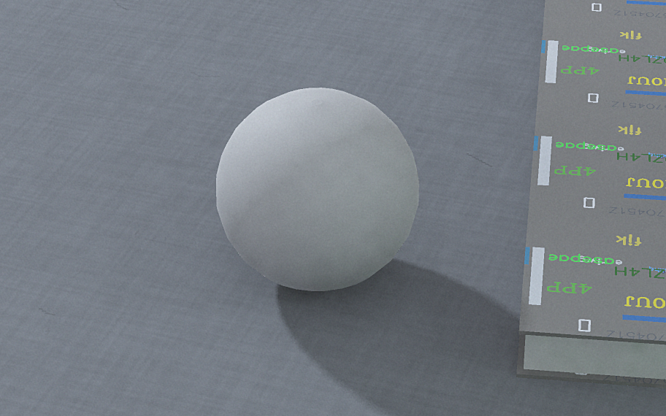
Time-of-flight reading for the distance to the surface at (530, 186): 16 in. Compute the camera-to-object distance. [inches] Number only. 16
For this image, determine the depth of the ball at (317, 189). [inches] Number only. 14.7
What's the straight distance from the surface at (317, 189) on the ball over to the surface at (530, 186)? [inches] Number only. 2
